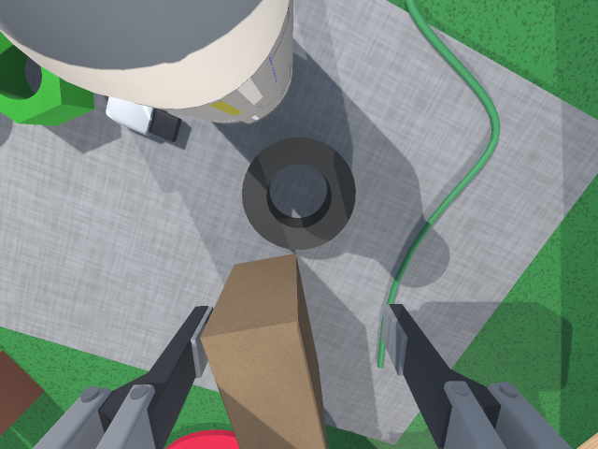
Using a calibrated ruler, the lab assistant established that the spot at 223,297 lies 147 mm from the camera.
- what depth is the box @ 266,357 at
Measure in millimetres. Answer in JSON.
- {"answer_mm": 121}
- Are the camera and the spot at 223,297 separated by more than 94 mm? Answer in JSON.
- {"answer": true}
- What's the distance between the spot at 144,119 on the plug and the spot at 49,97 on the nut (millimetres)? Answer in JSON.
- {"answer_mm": 41}
